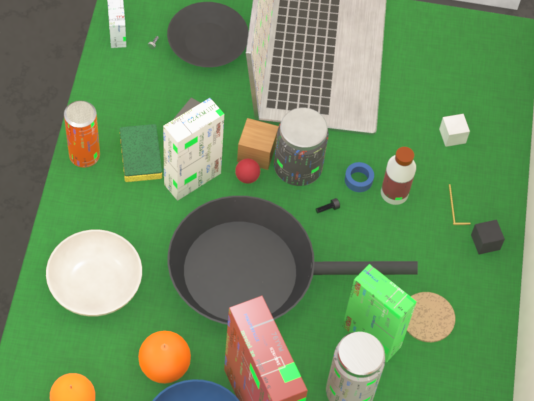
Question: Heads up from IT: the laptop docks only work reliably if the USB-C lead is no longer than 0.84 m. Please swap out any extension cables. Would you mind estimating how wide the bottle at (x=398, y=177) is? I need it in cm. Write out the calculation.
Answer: Distance ≈ 226.3 cm
Endpoints: (385, 171), (412, 179)
Apparent span = √((412 − 385)² + (179 − 171)²) = 28 px
Focal length ≈ 1360 px
Physical span = distance × apparent span ÷ focal length = 226.3 × 28 ÷ 1360 = 4.7 cm
